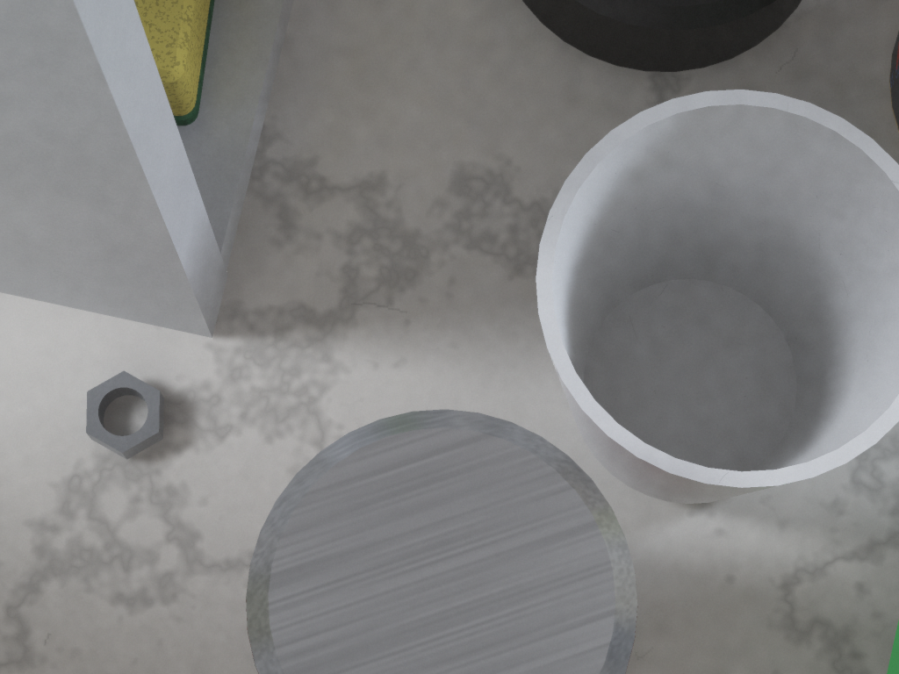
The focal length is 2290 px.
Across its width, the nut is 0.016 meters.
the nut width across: 0.016 meters
